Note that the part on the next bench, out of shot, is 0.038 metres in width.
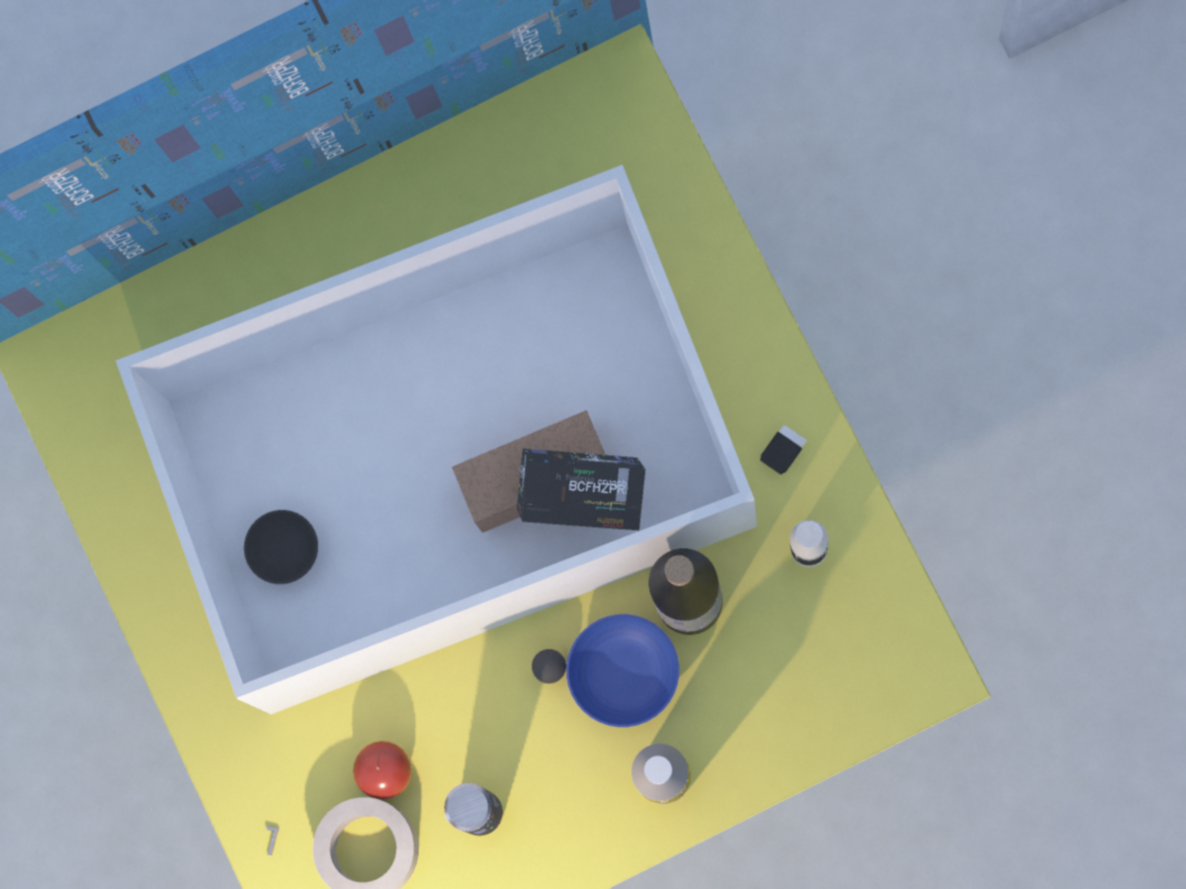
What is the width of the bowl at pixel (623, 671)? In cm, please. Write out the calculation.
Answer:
Distance from the camera ≈ 352.5 cm
Edges: (566, 670), (679, 670)
Span in pixels = 679 − 566 = 113 px
Focal length ≈ 3100 px
True span = distance from the camera × span in pixels ÷ focal length = 352.5 × 113 ÷ 3100 = 12.8 cm
